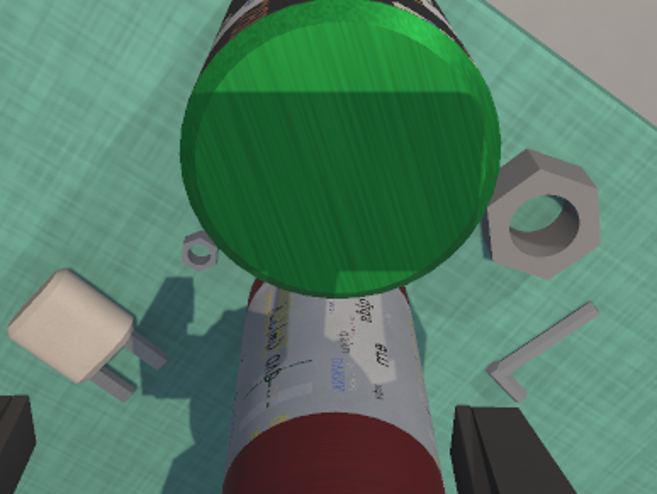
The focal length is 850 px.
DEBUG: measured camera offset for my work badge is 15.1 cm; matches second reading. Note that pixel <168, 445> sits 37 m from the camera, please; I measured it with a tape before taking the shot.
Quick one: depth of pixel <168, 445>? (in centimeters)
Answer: That 37 m doesn't fit this picture. I'd estimate 36.9 cm.
